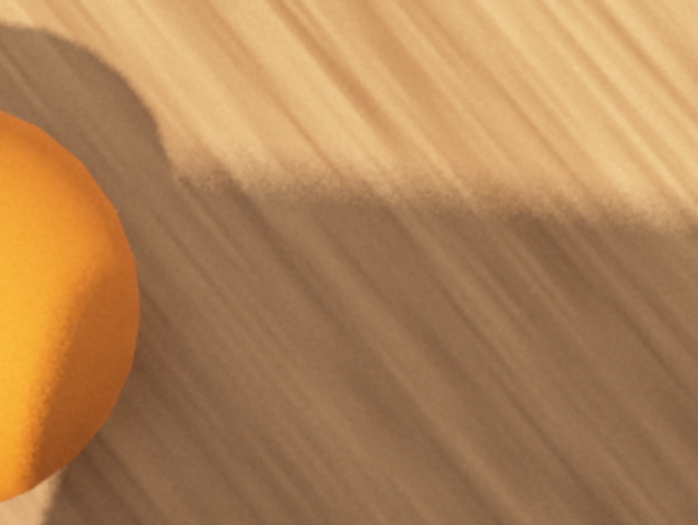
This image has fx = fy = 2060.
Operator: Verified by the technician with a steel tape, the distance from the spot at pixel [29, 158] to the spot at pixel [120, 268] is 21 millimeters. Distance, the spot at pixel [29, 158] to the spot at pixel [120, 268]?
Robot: 21 millimeters
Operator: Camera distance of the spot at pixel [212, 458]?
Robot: Approximately 335 millimeters
